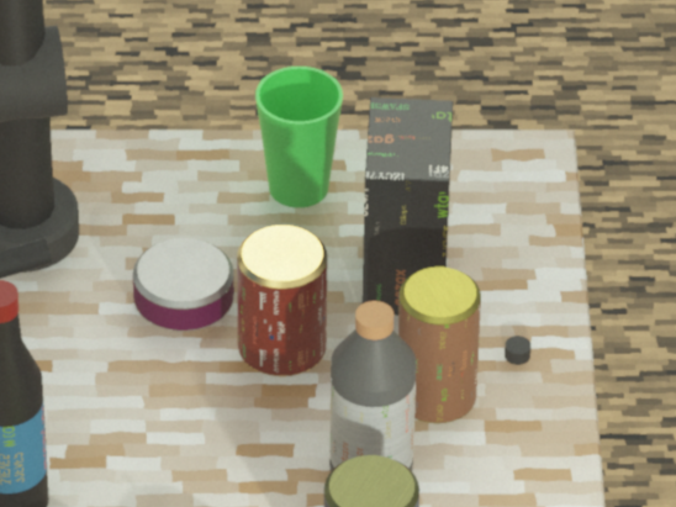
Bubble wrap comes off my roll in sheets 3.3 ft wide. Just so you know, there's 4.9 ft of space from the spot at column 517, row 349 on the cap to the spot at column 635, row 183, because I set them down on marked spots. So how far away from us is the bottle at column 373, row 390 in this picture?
10.7 ft
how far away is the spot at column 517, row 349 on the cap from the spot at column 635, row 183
4.9 ft
